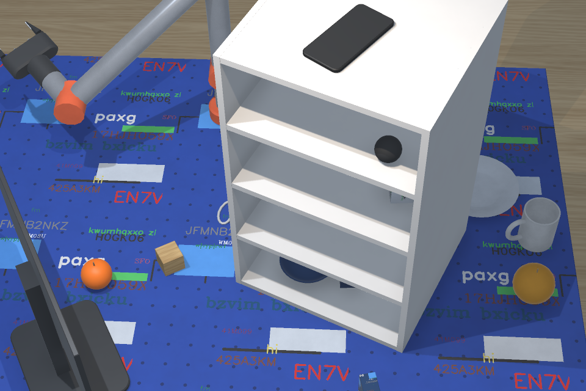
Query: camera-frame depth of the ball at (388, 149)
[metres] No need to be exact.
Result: about 1.5 meters
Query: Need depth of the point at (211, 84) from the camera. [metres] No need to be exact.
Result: about 2.2 meters
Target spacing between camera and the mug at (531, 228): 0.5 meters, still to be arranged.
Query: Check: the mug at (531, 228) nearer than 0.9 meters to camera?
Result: no
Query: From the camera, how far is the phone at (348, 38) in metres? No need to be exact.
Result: about 1.5 meters
